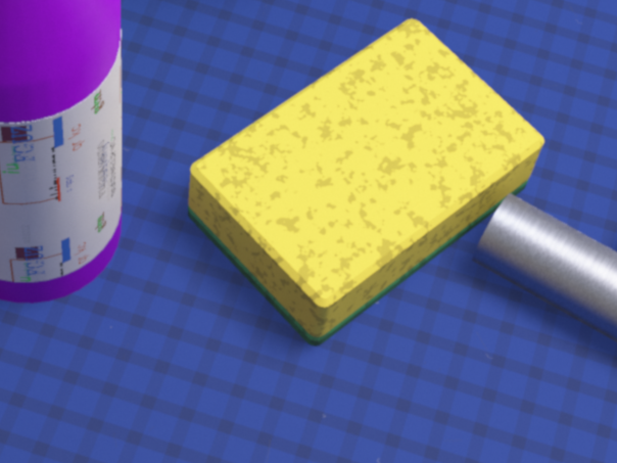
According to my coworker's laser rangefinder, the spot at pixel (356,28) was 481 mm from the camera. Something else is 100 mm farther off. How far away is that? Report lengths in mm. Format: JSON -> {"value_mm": 581}
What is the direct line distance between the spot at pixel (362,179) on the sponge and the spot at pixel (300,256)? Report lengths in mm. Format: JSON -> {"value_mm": 30}
